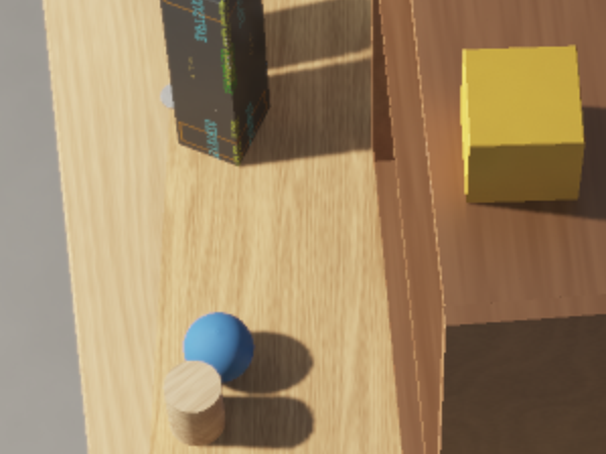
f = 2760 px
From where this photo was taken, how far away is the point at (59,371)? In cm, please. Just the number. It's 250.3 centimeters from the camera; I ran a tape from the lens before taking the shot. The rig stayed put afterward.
250.3
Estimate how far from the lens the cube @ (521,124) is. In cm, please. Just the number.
110.6
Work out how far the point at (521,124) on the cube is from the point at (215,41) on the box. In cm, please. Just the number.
55.2
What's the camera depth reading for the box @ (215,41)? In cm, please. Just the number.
163.6
